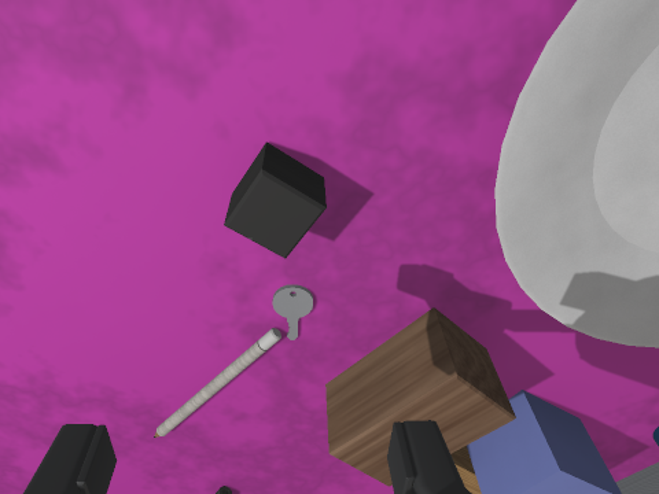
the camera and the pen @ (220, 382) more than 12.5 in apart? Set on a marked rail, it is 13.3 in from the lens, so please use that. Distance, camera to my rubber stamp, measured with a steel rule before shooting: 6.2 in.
yes
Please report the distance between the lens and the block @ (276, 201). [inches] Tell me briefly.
Depth: 8.9 in.
